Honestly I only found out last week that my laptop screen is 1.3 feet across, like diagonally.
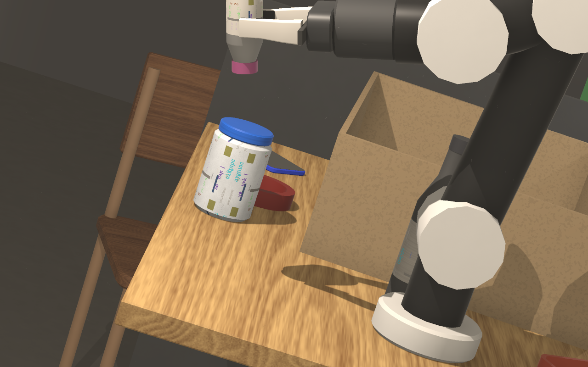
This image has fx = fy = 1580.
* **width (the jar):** 0.3 feet
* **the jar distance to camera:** 6.9 feet
